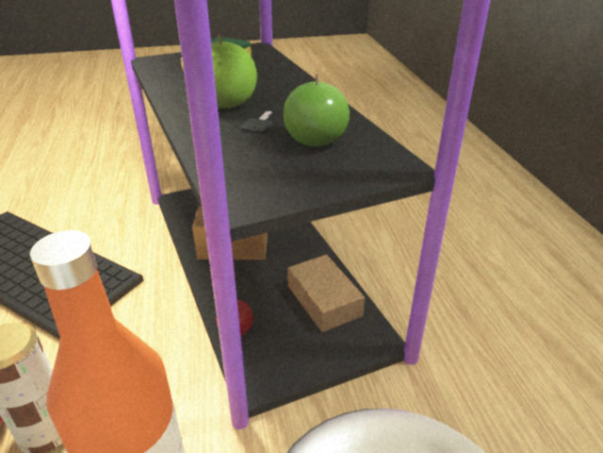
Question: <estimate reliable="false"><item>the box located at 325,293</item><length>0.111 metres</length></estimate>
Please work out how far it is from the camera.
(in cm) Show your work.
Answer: Physical size ≈ 9.5 cm
Opposite edges: (305, 262), (348, 321)
Apparent size = sqrt((348 - 305)^2 + (321 - 262)^2) = 73 px
Focal length ≈ 510 px
Depth = focal length * physical size / apparent size = 510 * 9.5 / 73 = 66.4 cm
